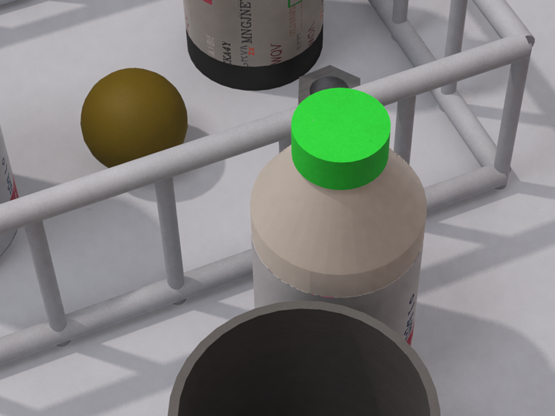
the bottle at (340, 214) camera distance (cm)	42.7
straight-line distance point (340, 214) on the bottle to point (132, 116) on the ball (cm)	14.1
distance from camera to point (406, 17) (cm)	60.7
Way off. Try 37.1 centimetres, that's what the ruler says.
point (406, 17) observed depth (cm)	37.1
